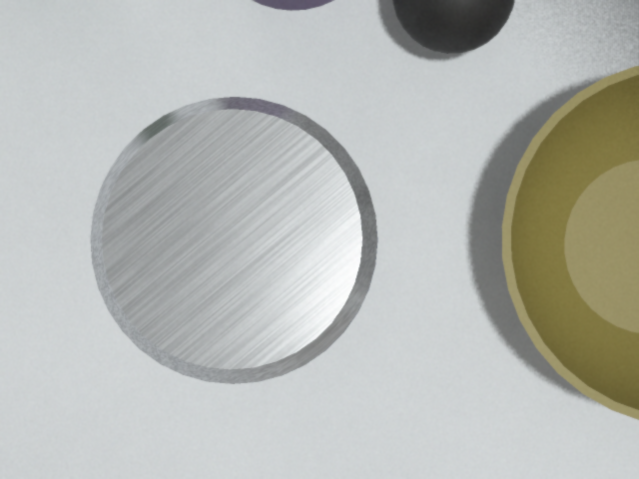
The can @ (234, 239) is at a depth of 239 millimeters.
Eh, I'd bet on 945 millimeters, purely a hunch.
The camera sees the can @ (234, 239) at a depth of 239 millimeters.
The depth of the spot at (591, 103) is 318 millimeters.
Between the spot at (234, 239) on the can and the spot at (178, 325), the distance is 26 millimeters.
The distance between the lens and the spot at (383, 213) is 349 millimeters.
